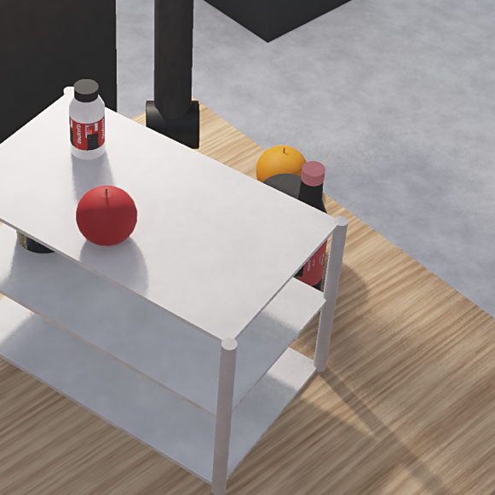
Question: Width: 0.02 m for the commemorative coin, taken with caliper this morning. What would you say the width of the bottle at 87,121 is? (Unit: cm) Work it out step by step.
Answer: Depth ≈ 154.9 cm
Edge pixels: (69, 119), (104, 118)
Apparent size = √((104 − 69)² + (119 − 118)²) = 35 px
Focal length ≈ 1270 px
Physical size = depth × apparent size / focal length = 154.9 × 35 / 1270 = 4.3 cm
